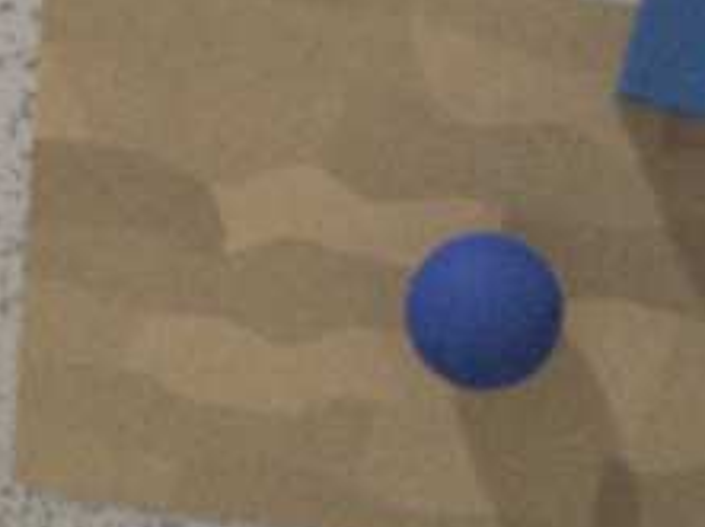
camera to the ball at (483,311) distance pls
about 400 millimeters
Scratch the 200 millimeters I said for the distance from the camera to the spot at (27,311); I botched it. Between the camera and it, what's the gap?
about 499 millimeters
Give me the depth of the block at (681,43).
about 395 millimeters
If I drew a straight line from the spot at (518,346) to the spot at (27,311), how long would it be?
about 230 millimeters
